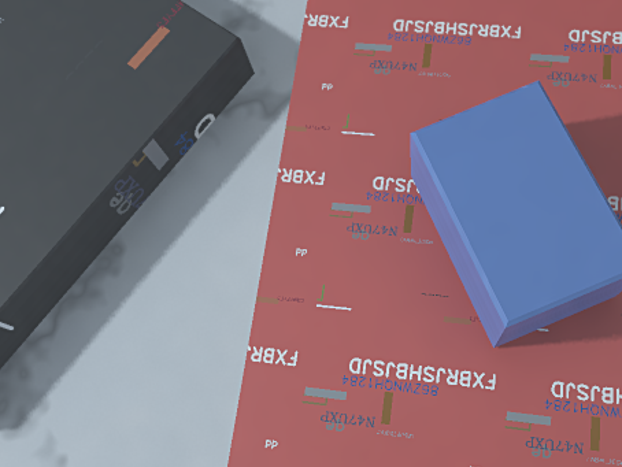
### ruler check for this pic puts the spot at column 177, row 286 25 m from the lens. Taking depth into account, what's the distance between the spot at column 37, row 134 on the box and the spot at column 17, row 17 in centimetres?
4.9 centimetres

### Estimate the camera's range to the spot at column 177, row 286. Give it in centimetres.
I think there's been a mix-up: it looks like 24.6 centimetres, not 25 m.

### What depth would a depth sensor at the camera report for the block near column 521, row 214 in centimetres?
18.9 centimetres

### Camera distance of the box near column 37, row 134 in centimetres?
24.5 centimetres

